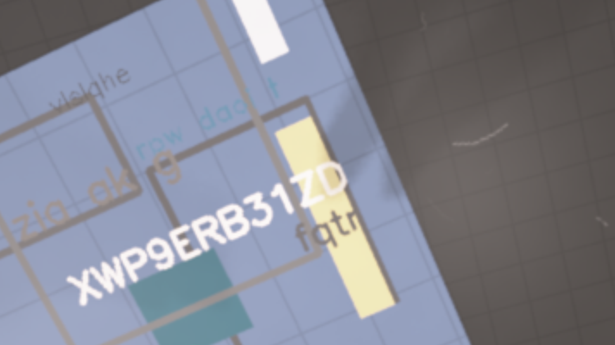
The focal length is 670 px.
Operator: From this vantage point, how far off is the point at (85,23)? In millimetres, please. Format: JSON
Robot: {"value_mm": 214}
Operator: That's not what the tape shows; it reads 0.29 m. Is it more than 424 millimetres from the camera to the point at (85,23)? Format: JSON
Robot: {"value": false}
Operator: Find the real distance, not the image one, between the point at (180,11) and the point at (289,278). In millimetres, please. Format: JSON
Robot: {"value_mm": 131}
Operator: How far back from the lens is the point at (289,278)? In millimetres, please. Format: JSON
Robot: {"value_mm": 316}
